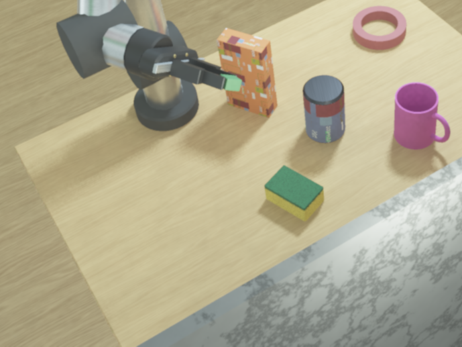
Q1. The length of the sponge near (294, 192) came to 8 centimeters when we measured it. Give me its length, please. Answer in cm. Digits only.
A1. 8

